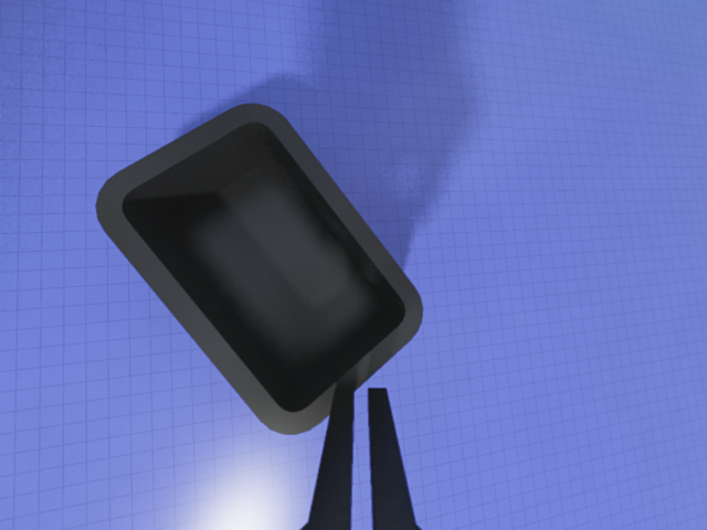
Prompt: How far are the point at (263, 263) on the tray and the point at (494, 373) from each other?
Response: ~14.4 cm

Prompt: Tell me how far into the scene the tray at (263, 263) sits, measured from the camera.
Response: ~13.1 cm

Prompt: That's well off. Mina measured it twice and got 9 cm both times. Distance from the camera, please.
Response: 9 cm

